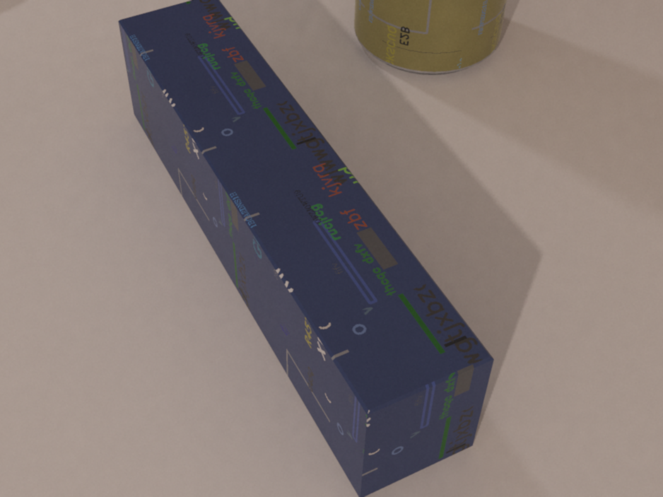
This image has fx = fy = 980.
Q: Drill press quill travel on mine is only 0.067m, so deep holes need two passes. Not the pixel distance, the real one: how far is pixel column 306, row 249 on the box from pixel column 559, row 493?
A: 0.105m
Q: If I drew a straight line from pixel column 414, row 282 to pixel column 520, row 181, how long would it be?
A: 0.116m
